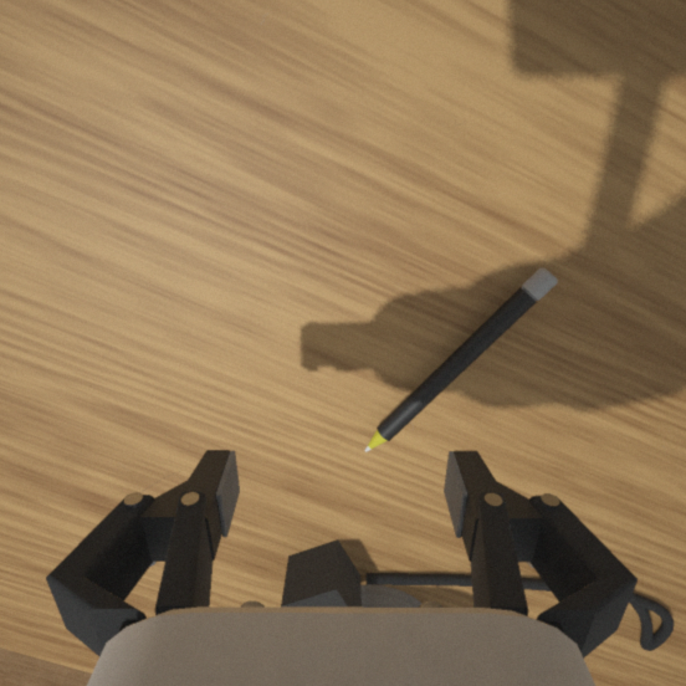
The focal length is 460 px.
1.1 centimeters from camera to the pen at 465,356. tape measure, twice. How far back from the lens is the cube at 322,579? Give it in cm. I'd estimate 24.6 centimeters.
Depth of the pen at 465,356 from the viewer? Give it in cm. It looks closer to 20.7 centimeters, so I'd double-check that 1.1 centimeters.
